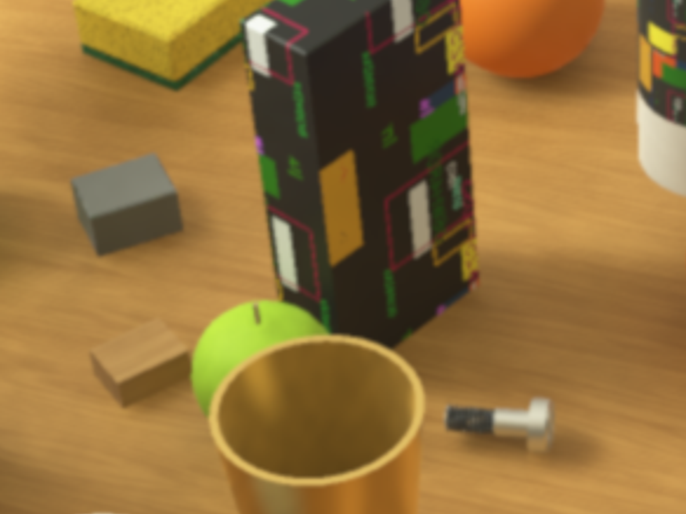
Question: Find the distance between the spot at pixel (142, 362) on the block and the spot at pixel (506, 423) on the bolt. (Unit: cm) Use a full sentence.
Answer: The vector from the spot at pixel (142, 362) on the block to the spot at pixel (506, 423) on the bolt has a length of 16.5 cm.

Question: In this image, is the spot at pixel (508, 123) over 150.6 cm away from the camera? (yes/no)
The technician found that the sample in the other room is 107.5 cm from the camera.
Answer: No

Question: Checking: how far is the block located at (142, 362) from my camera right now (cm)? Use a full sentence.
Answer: The camera is separated from the block located at (142, 362) by 106.9 cm.

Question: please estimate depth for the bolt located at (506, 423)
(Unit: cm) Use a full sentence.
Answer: The bolt located at (506, 423) has a depth from the camera of 102.1 cm.

